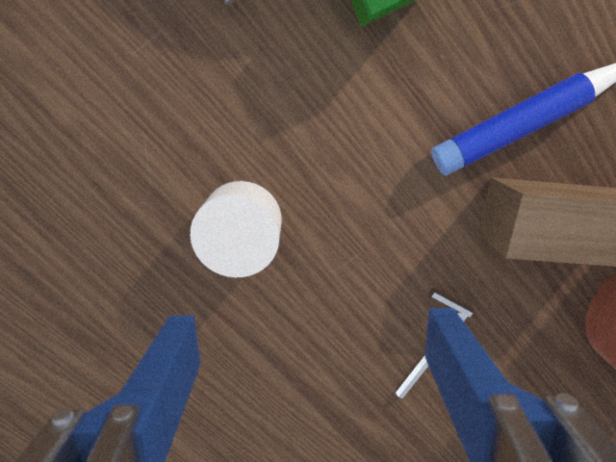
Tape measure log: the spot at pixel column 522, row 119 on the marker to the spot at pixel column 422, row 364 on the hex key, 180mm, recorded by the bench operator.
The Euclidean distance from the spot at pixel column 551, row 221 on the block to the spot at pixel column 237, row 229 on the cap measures 177mm.
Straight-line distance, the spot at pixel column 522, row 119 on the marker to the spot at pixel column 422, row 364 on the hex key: 180mm.
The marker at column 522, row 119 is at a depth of 240mm.
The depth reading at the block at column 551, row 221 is 236mm.
